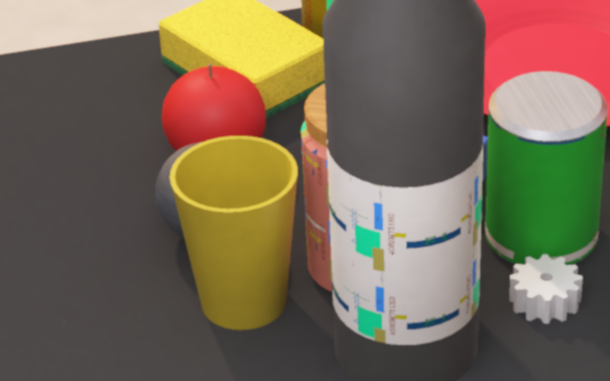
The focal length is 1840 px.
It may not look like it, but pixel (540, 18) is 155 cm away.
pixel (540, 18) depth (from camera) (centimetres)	155
